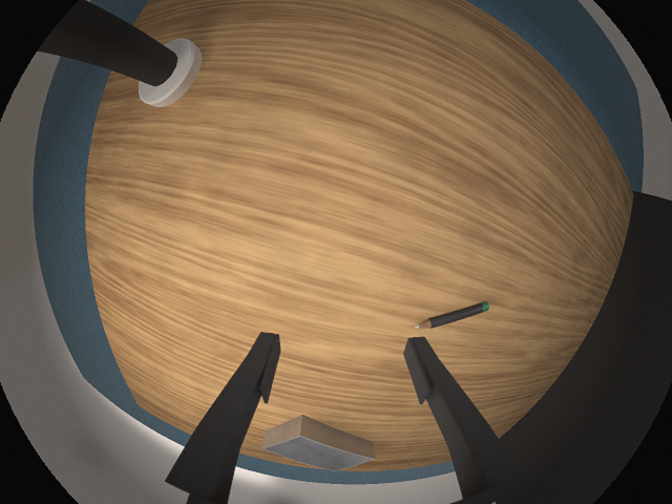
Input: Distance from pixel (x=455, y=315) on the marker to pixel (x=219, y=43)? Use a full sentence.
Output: Measured point to point, pixel (x=455, y=315) on the marker and pixel (x=219, y=43) are 16.9 in apart.
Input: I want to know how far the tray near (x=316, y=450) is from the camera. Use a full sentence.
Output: Relative to the camera, the tray near (x=316, y=450) sits at a depth of 14.3 in.
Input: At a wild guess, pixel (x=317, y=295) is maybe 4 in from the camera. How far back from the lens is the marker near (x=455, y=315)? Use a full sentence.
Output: In camera coordinates, the marker near (x=455, y=315) has a depth of 9.5 in.
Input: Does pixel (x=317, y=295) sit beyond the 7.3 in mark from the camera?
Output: yep
